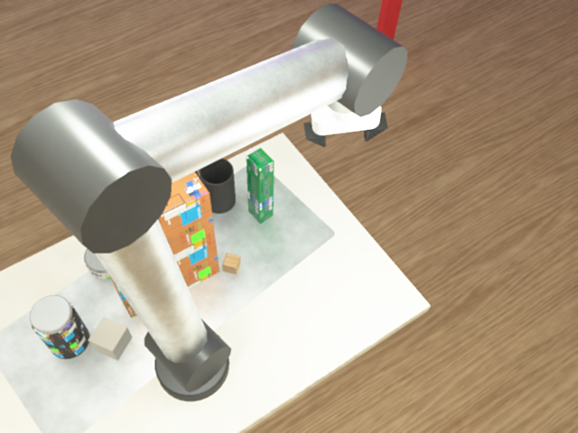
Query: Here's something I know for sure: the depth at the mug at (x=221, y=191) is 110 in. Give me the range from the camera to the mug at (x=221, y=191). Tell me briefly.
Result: 110 in, going by the figure you gave.
